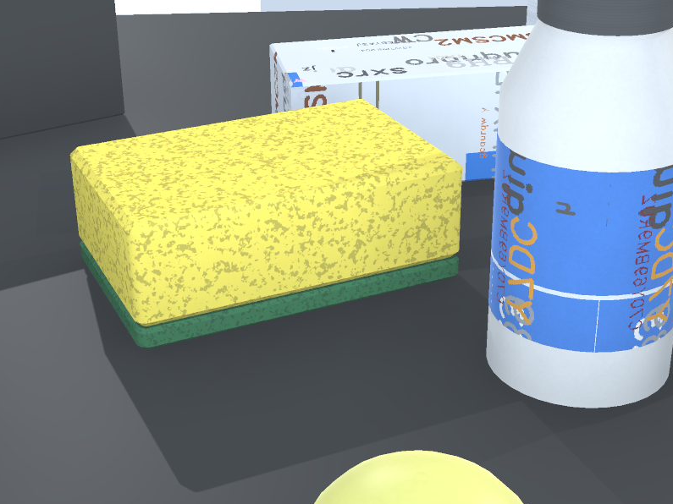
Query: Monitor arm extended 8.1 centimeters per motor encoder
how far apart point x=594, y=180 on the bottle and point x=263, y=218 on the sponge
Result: around 8.7 centimeters
